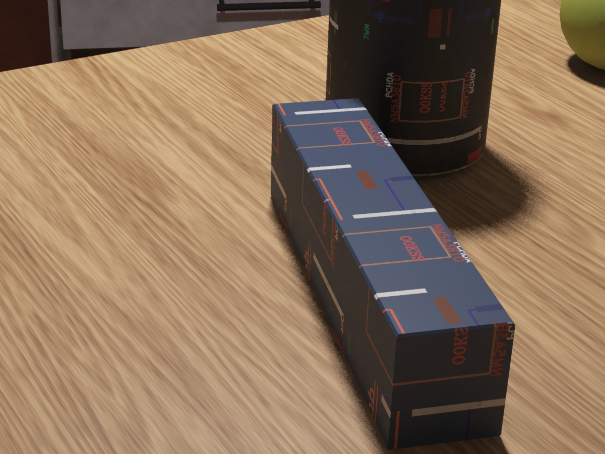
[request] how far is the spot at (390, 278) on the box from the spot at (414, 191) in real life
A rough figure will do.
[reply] 6 cm
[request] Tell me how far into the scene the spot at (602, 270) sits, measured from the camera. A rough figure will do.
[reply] 49 cm
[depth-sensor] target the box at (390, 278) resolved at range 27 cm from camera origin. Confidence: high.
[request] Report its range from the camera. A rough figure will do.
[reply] 27 cm
